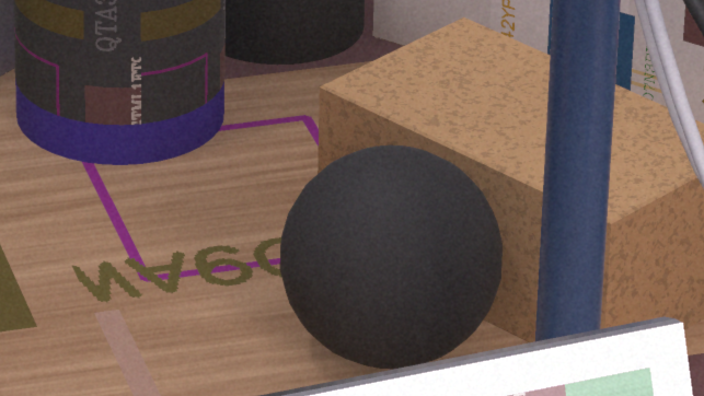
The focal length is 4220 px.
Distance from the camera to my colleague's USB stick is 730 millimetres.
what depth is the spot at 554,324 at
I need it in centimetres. The camera sees the spot at 554,324 at a depth of 115.3 centimetres.
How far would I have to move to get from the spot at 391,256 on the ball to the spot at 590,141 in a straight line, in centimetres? A straight line from the spot at 391,256 on the ball to the spot at 590,141 would be 12.1 centimetres long.
